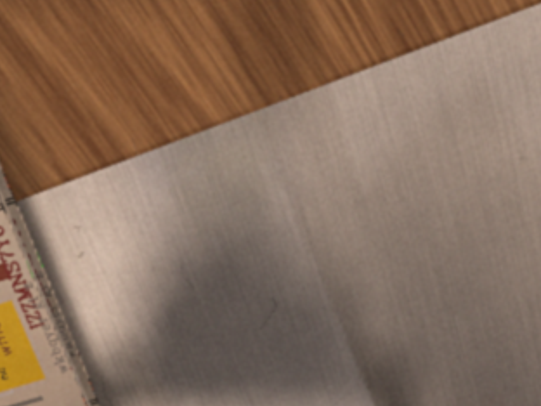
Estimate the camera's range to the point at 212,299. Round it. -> approx. 0.14 metres
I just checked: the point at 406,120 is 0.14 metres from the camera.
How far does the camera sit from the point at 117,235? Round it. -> approx. 0.14 metres
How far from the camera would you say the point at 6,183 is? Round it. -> approx. 0.13 metres
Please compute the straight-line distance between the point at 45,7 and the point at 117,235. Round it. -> approx. 0.05 metres
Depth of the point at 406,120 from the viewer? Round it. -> 0.14 metres
